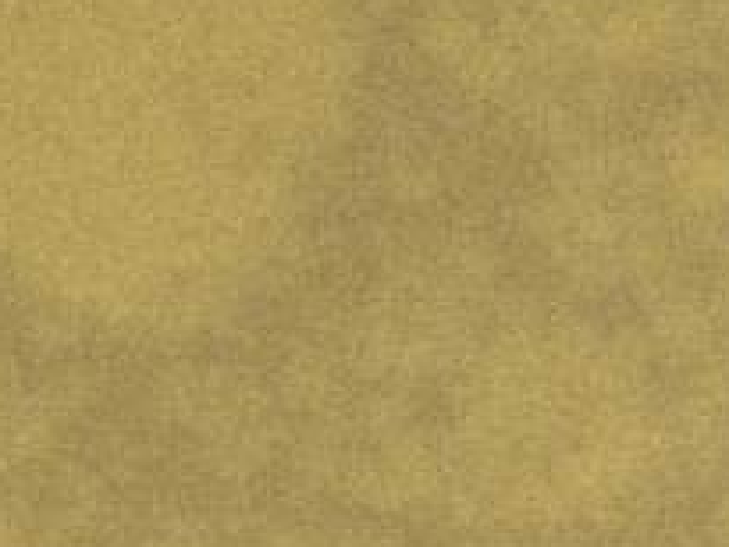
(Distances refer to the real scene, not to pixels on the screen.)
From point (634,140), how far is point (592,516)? ~6.7 cm
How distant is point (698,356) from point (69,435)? ~11.3 cm
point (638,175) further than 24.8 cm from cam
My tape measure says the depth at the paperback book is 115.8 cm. No
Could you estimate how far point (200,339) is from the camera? About 22.2 cm.
